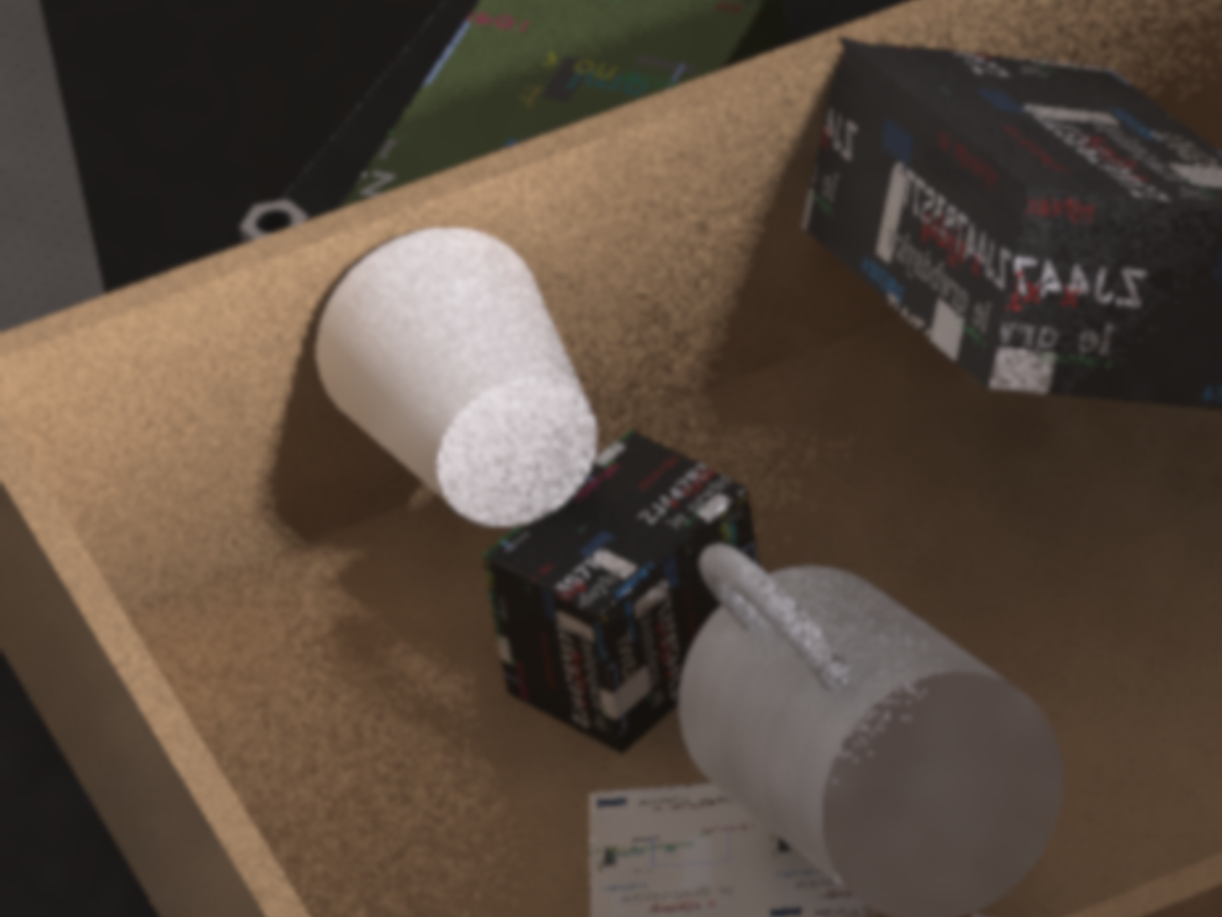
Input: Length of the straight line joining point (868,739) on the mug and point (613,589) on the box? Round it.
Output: ~0.2 metres.
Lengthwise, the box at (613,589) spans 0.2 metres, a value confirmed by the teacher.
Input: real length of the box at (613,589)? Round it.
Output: 0.2 metres.
